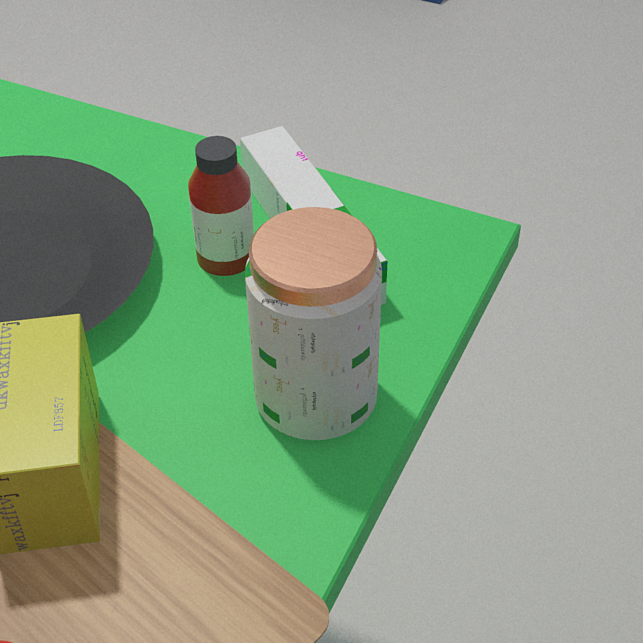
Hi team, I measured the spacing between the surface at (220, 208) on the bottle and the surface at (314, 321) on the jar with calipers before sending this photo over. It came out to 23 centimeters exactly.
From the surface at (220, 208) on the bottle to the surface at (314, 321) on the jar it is 23 centimeters.
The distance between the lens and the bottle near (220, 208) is 99.7 centimeters.
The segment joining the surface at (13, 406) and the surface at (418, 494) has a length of 111.2 centimeters.
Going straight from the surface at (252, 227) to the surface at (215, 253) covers 4.2 centimeters.
